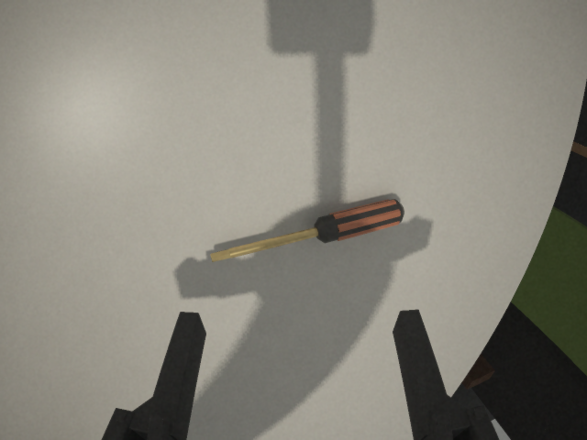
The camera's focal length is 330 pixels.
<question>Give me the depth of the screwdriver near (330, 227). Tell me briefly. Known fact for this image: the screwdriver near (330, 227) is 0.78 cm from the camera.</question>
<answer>It looks closer to 17.4 cm, so I'd double-check that 0.78 cm.</answer>
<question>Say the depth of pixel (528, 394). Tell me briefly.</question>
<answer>Somewhere near 155.5 cm.</answer>
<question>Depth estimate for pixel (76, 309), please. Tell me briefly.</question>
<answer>Estimated at 16.6 cm.</answer>
